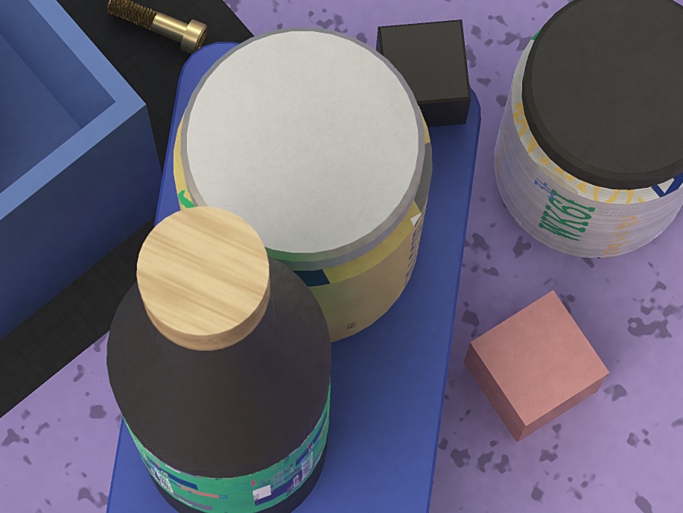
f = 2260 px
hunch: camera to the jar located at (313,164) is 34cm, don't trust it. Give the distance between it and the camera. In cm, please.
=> 64.5cm
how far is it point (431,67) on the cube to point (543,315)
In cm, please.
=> 10.6cm
